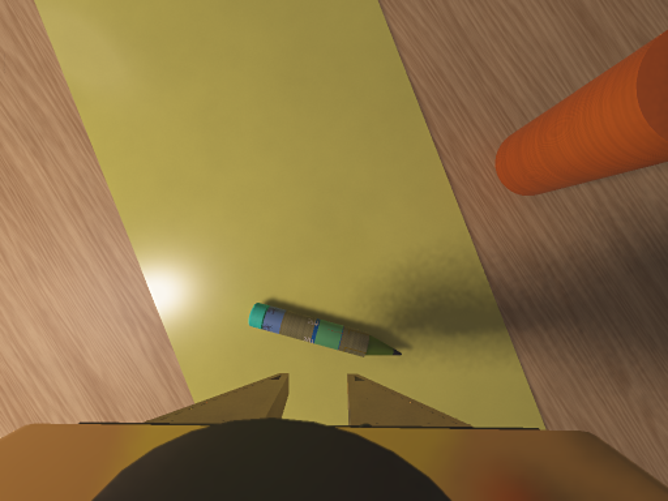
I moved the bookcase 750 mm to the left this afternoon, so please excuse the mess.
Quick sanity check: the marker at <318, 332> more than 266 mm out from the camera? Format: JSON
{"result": false}
